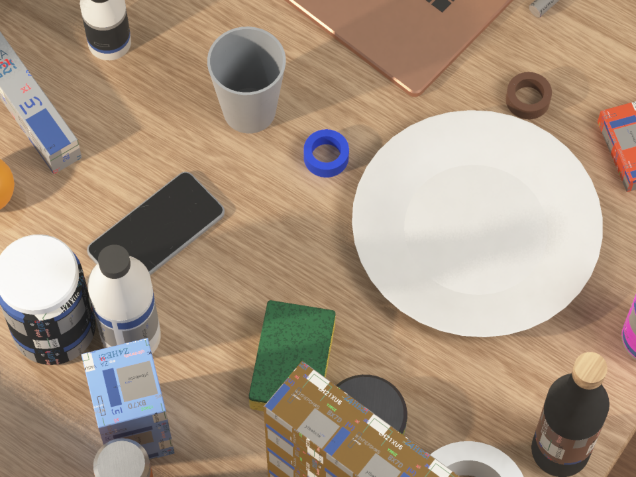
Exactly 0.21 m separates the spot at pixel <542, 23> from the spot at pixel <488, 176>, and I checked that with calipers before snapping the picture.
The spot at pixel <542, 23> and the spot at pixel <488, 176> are 0.21 m apart.
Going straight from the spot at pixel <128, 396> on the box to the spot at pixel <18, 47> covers 0.51 m.
